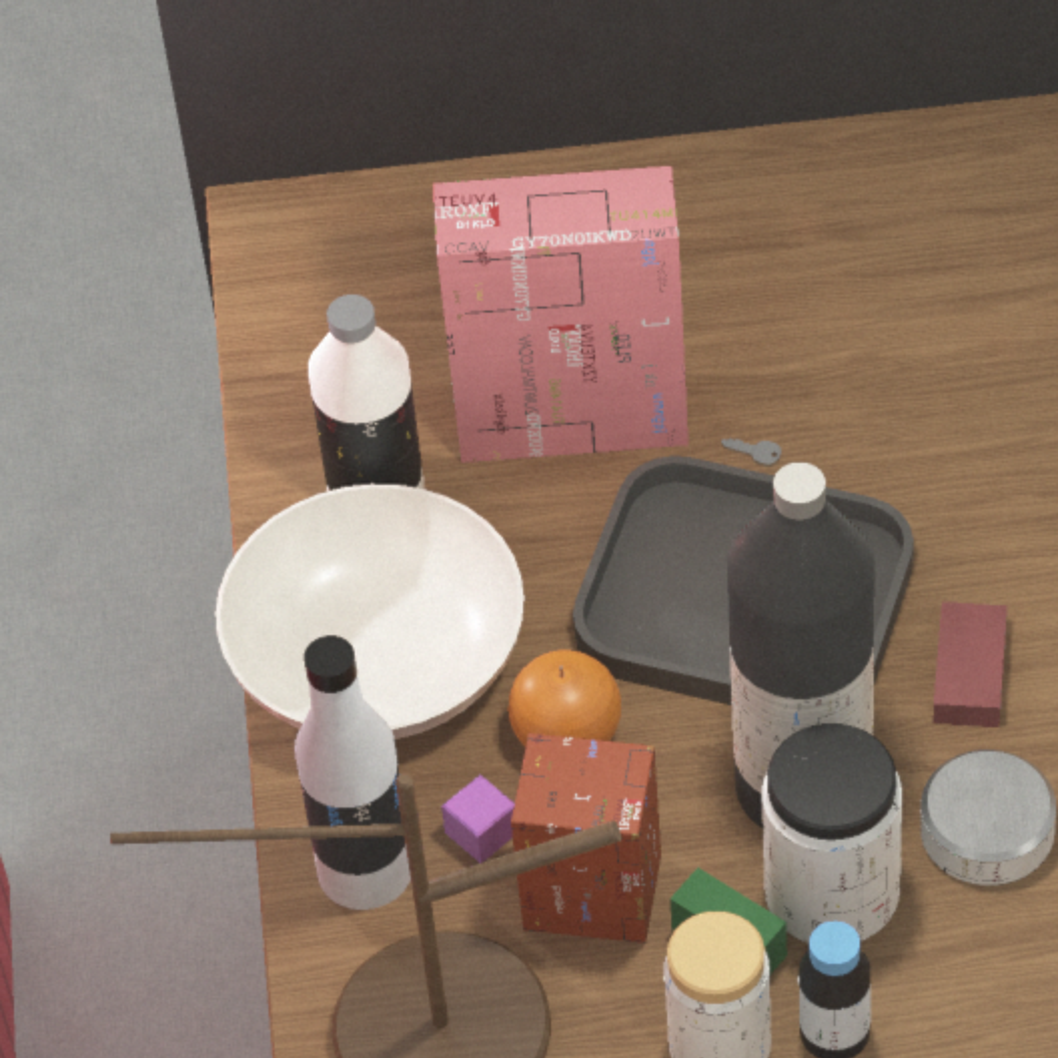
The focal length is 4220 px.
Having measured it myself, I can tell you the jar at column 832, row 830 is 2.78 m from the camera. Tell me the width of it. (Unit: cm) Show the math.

Depth = 278.0 cm (as stated)
Endpoints: (764, 833), (900, 833)
Size in pixels = 900 - 764 = 136 px
Real size = depth × size in pixels / focal length = 278.0 × 136 / 4220 = 9.0 cm
